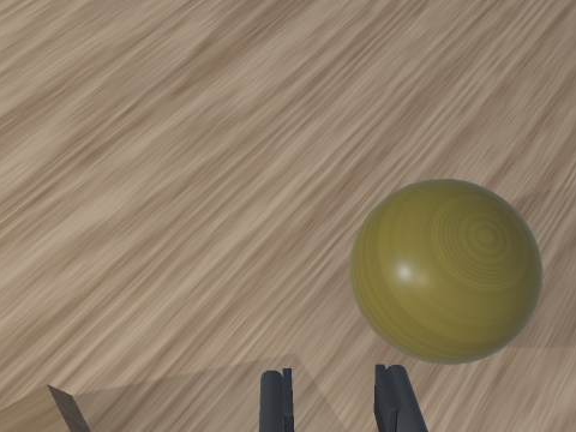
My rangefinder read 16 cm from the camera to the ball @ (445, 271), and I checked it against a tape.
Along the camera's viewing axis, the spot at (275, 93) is 25.4 cm out.
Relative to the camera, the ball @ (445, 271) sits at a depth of 16 cm.
